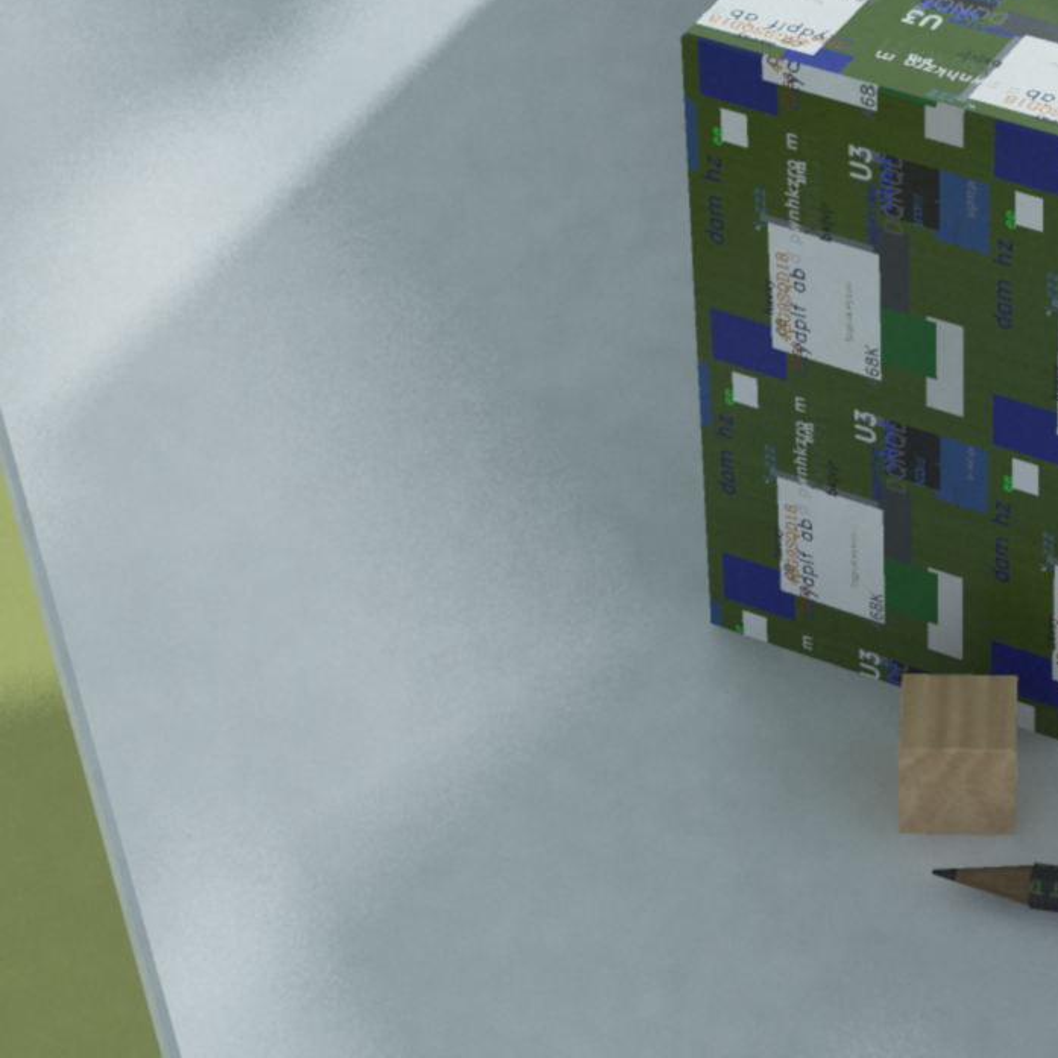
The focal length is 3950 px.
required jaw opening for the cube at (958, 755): 2.5 centimeters.
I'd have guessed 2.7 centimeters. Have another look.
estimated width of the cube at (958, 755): 2.5 centimeters.
